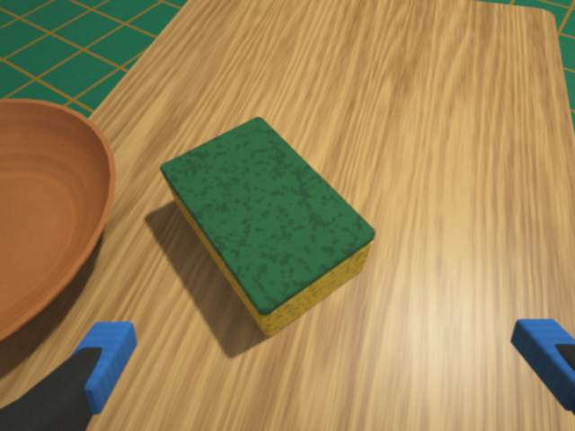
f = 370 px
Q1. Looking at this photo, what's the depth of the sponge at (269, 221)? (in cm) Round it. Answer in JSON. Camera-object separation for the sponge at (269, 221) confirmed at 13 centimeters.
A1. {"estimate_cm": 13}

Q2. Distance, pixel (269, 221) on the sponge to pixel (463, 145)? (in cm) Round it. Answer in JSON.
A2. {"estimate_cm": 12}

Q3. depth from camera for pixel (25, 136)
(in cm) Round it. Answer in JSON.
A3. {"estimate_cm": 18}

